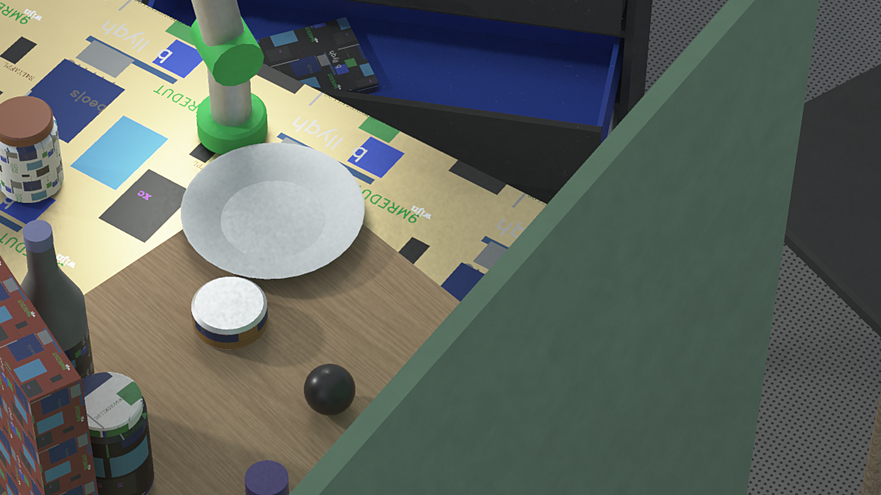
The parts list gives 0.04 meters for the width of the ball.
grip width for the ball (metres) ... 0.04
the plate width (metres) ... 0.15
